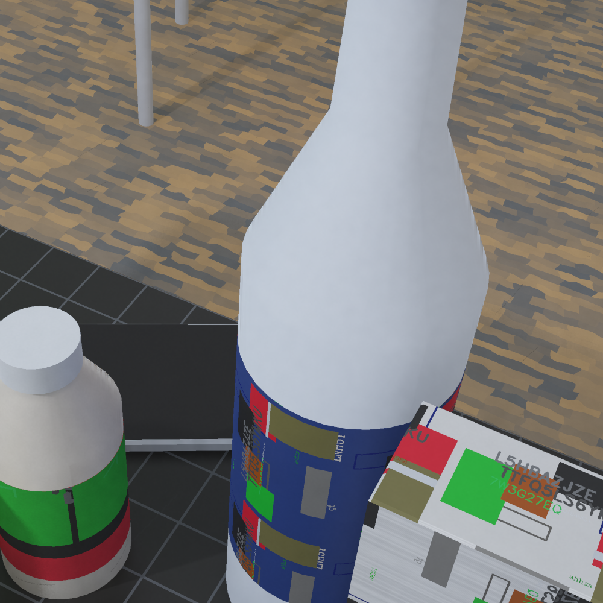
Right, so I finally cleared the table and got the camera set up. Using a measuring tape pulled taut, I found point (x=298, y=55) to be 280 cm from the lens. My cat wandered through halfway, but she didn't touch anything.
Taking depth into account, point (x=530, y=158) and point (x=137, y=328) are 201.5 cm apart.
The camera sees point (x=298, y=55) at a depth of 280 cm.
